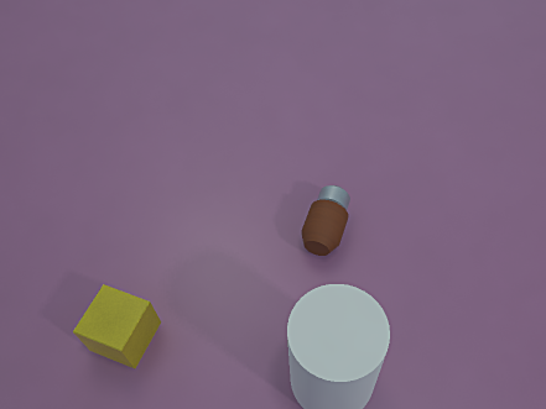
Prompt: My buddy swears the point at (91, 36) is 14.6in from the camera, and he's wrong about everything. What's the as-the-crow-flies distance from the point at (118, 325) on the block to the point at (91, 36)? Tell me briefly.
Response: Estimated: 9.7in.

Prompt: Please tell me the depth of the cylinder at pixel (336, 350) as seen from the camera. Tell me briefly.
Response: Estimated at 8.2in.

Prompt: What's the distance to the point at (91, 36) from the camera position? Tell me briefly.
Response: Depth: 16.2in.

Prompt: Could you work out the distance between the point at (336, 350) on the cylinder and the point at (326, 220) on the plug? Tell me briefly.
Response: About 3.6in.

